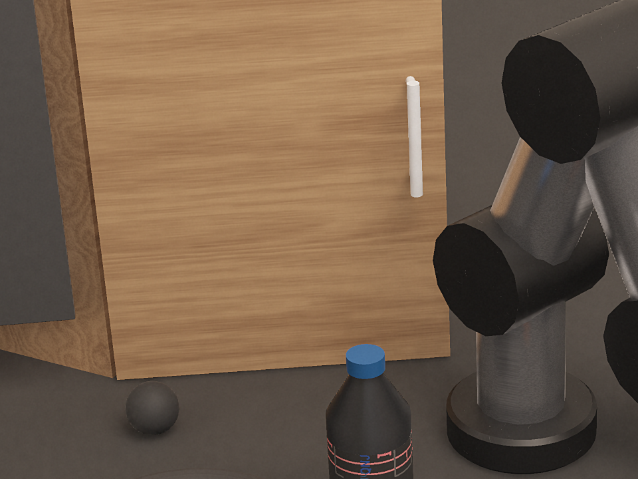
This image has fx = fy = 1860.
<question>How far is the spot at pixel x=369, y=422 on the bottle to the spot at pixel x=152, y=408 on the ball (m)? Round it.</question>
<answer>Straight line: 0.3 metres.</answer>
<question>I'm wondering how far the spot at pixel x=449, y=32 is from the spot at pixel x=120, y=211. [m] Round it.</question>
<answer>It's about 0.9 metres.</answer>
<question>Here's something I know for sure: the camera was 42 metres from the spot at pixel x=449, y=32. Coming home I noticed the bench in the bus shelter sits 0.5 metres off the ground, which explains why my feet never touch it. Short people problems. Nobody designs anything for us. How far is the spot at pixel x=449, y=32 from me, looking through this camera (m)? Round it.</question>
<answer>That 42 metres doesn't fit this picture. I'd estimate 2.5 metres.</answer>
